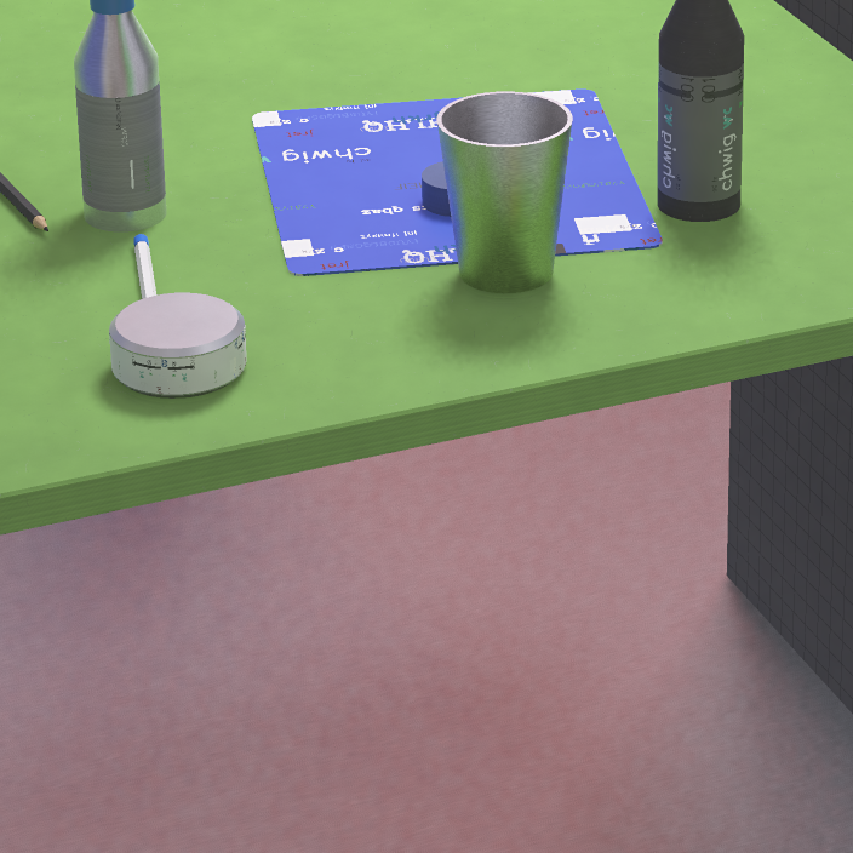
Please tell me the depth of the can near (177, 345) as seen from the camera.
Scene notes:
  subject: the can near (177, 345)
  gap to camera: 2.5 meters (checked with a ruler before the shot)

2.5 meters

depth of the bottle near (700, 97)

around 2.72 meters

